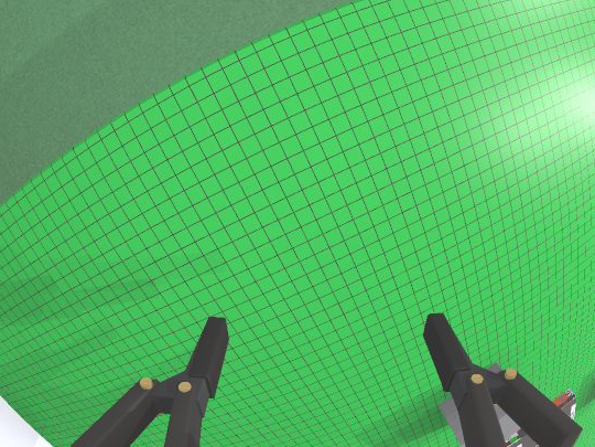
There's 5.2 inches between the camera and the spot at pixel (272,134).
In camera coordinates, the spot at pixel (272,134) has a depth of 5.2 inches.
